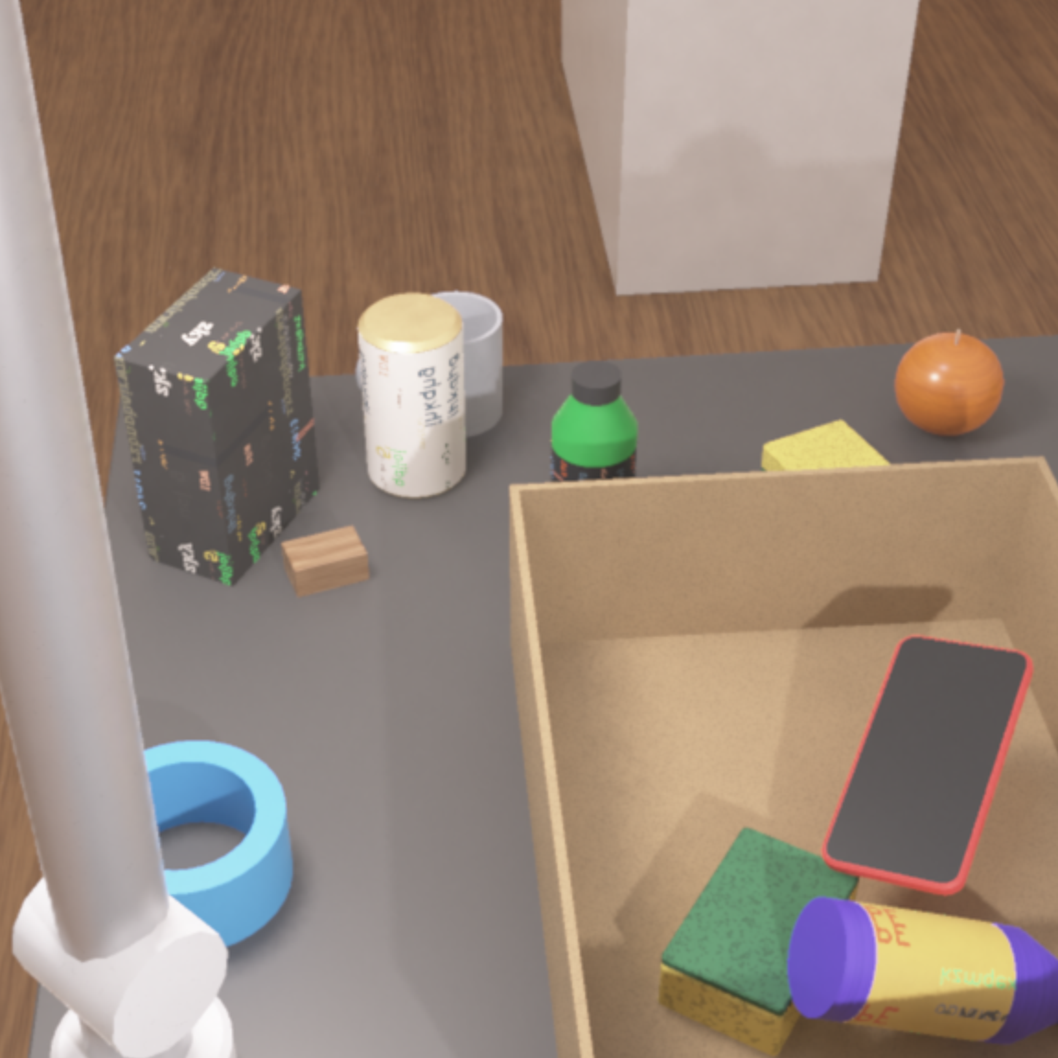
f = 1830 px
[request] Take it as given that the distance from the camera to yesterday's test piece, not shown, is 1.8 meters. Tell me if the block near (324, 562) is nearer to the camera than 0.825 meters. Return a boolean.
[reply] false
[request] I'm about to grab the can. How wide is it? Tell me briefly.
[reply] The physical width of the can comes out to 0.063 meters.
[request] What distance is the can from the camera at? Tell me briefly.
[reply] In camera coordinates, the can has a depth of 1.154 meters.
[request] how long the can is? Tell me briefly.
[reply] Along its longest axis, the can measures 0.132 meters.
